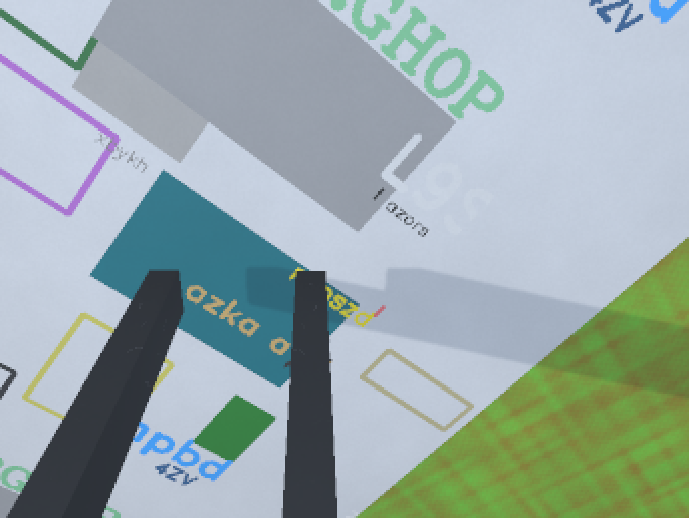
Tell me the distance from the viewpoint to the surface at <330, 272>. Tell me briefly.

14.2 cm from the camera.

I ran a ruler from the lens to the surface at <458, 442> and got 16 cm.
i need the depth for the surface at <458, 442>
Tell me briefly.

The answer is 16 cm.

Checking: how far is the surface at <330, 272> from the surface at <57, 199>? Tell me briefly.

I get 6.5 cm.

